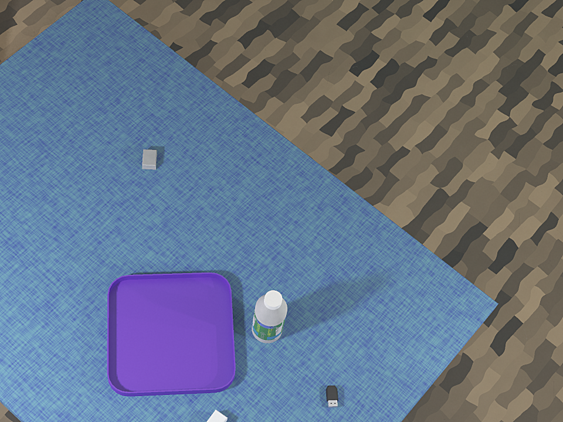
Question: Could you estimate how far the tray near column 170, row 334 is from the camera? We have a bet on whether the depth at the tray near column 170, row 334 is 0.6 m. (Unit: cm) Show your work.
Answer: True size ≈ 22.2 cm
Edge pixels: (107, 336), (233, 331)
Size in the image = sqrt((233 - 107)^2 + (336 - 331)^2) = 126 px
Focal length ≈ 1030 px
Distance = focal length * true size / size in the image = 1030 * 22.2 / 126 = 181.5 cm
